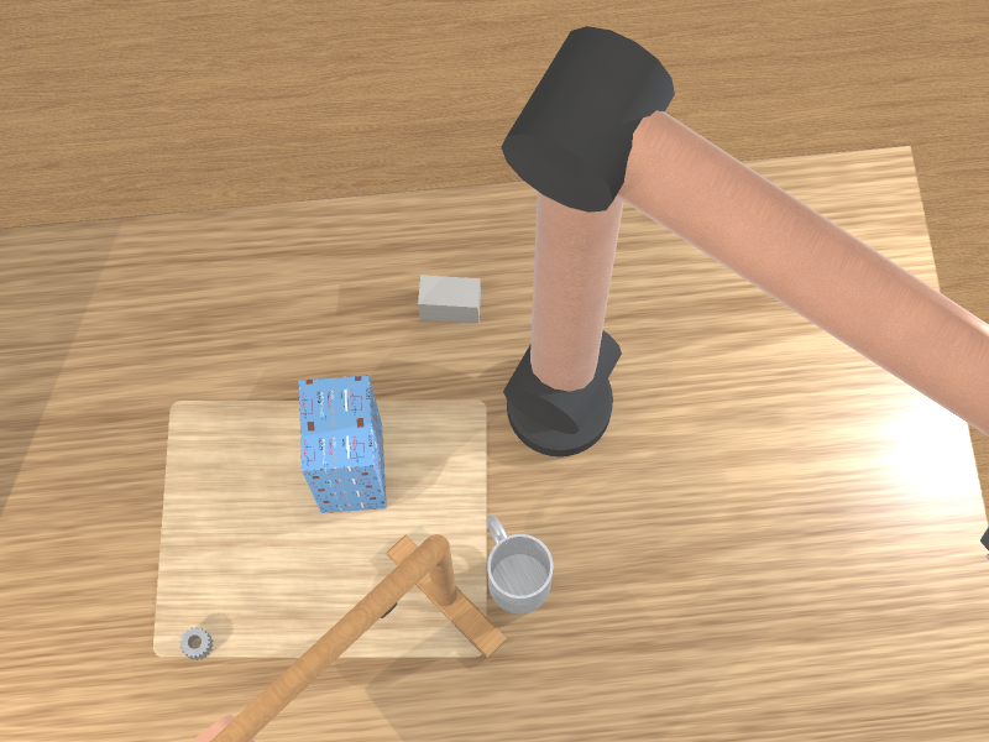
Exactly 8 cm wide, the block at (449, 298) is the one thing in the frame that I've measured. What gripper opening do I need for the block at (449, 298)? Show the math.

Physical span = 8.0 cm (given)
So the width is 8.0 cm.
